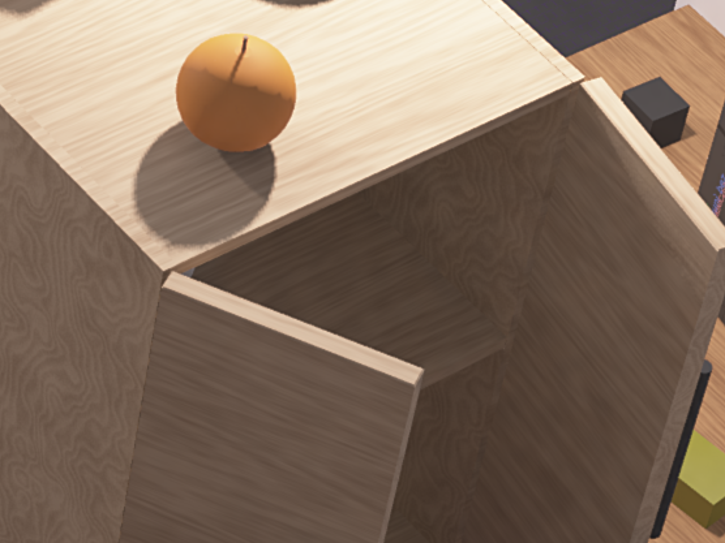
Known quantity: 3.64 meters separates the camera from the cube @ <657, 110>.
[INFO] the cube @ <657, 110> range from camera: 3.64 meters
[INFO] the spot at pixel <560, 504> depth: 3.08 meters
